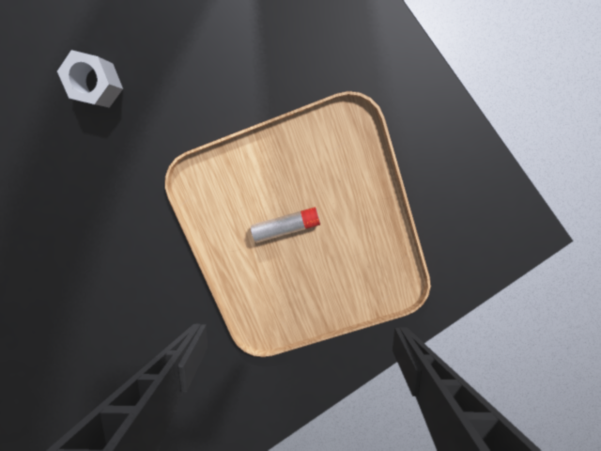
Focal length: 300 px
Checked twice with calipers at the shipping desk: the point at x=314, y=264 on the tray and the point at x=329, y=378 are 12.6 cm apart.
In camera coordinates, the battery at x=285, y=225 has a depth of 25.5 cm.
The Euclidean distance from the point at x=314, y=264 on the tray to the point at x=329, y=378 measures 12.6 cm.
